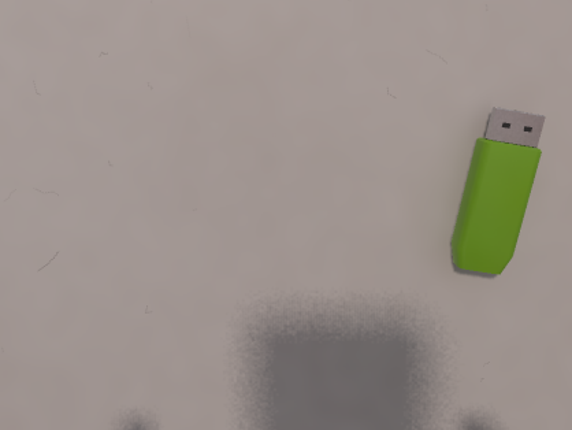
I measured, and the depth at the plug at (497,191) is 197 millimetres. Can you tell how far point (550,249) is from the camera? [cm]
21.3 cm.
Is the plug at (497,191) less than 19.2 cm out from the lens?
no
